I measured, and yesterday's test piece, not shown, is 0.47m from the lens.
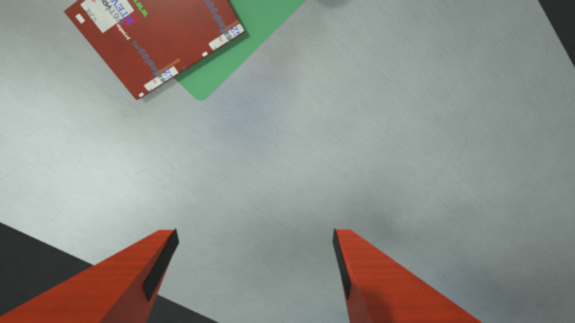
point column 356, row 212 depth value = 0.537m
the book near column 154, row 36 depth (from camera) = 0.365m
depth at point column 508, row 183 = 0.524m
